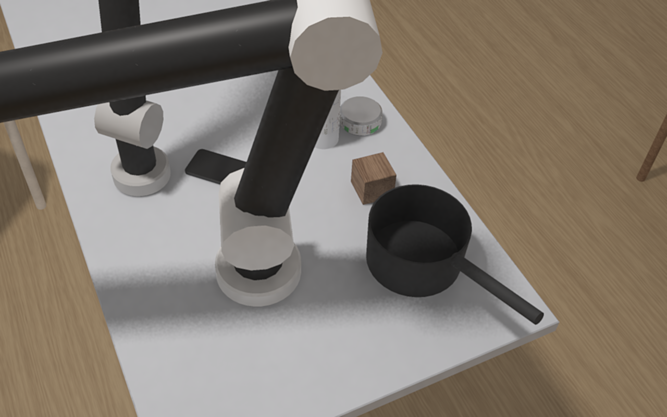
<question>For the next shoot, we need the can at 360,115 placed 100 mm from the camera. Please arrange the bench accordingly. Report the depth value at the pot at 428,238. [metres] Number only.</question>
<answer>1.37</answer>
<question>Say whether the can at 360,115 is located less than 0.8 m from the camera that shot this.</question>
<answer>No</answer>
